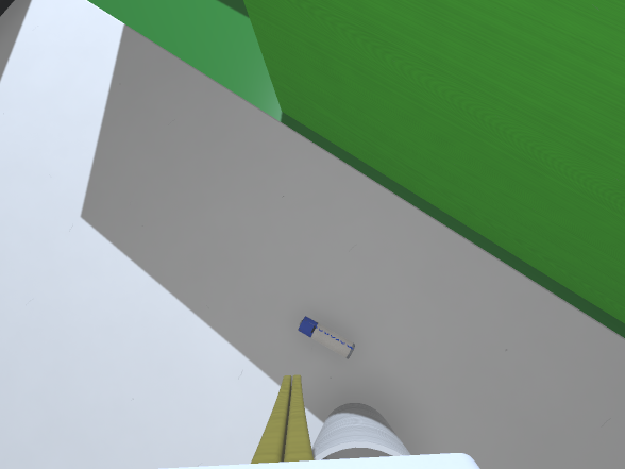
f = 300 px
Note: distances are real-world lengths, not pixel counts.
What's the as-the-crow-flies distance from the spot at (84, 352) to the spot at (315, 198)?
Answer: 27.5 centimetres.
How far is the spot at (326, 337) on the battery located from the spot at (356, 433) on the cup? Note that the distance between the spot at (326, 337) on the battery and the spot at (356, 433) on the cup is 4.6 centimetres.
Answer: 4.6 centimetres.
